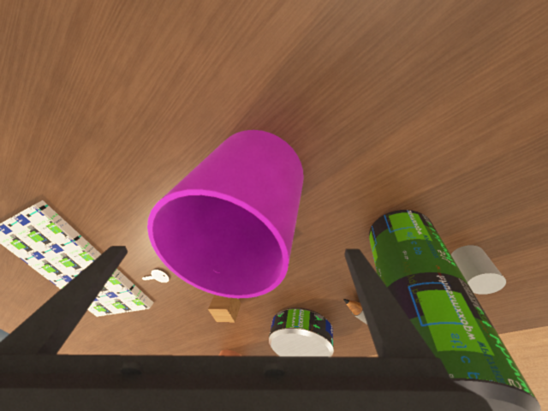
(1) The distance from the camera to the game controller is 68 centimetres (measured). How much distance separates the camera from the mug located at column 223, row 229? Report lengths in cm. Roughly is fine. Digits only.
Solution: 20
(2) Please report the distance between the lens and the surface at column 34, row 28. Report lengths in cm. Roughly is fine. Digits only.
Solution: 18
